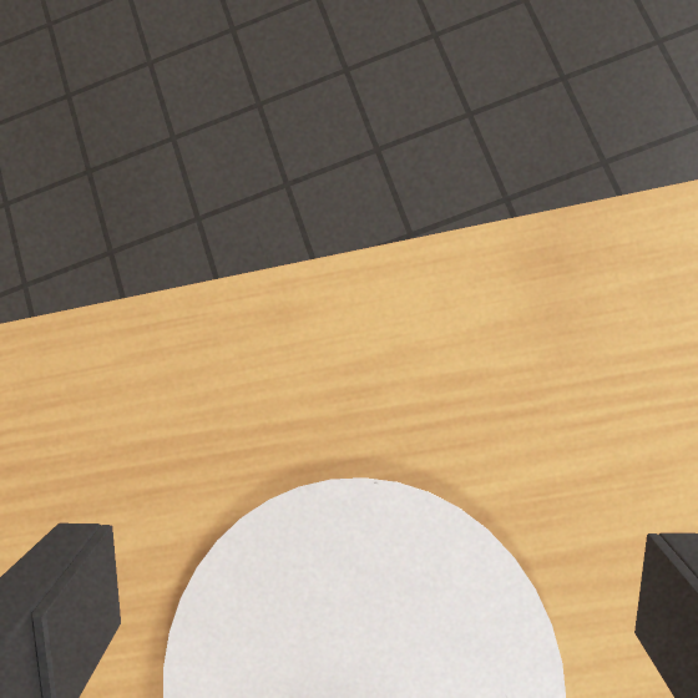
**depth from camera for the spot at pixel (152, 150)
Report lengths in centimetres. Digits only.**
21

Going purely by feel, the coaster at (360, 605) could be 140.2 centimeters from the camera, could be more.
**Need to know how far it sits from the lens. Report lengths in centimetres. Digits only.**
16.9

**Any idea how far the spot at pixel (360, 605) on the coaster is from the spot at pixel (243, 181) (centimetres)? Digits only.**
13

